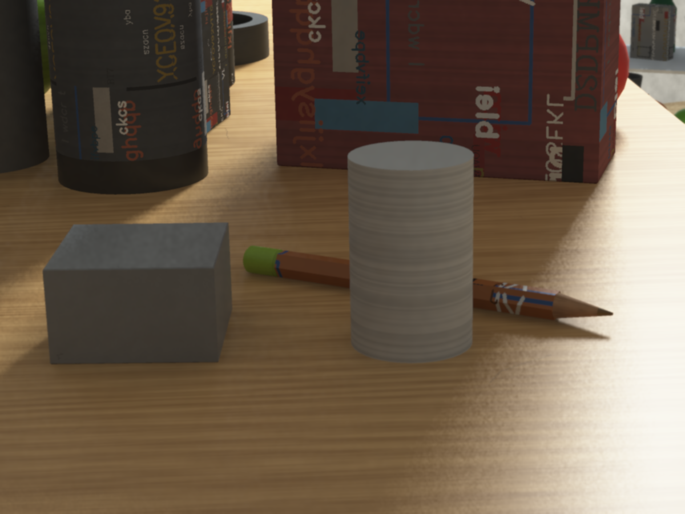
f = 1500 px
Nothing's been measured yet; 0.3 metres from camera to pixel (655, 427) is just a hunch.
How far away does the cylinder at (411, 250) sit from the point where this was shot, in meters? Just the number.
0.448
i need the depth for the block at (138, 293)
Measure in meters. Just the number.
0.456
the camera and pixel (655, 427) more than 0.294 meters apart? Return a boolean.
true
